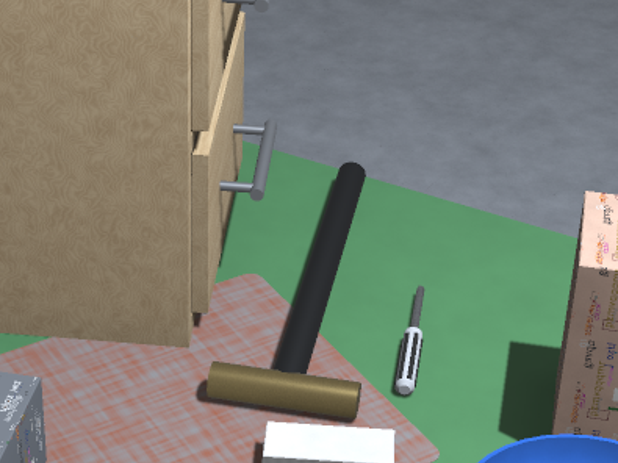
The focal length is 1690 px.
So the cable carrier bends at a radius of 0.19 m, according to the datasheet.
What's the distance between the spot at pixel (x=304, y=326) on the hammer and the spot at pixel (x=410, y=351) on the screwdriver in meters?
0.083 m

